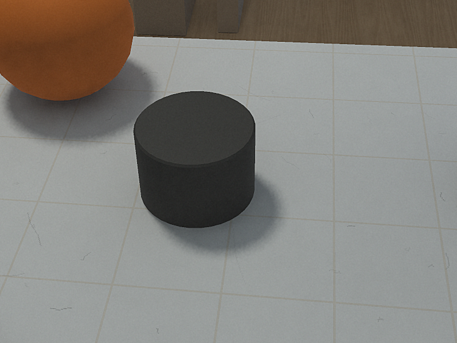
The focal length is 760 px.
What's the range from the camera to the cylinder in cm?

26.6 cm

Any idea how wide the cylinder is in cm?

4.3 cm

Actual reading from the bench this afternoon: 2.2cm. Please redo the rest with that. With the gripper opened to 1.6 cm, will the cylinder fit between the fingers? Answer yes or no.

no

